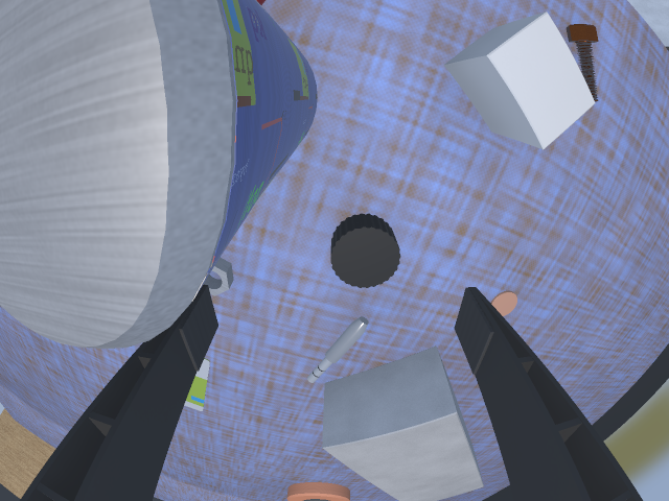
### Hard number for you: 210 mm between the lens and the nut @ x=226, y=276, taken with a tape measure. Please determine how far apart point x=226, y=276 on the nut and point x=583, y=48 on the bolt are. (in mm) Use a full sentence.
The vector from point x=226, y=276 on the nut to point x=583, y=48 on the bolt has a length of 300 mm.

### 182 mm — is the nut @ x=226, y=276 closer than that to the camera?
Nope.

